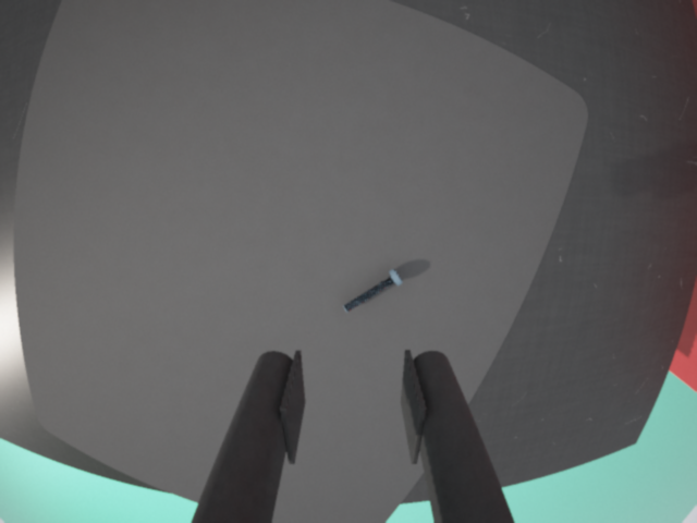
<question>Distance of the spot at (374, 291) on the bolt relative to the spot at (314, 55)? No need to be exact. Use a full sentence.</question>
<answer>The straight-line distance between the spot at (374, 291) on the bolt and the spot at (314, 55) is 13 cm.</answer>
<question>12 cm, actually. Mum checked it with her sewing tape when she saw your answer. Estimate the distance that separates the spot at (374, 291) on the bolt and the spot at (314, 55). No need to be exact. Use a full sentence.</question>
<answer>Measured in 3D, the distance from the spot at (374, 291) on the bolt to the spot at (314, 55) is 12 cm.</answer>
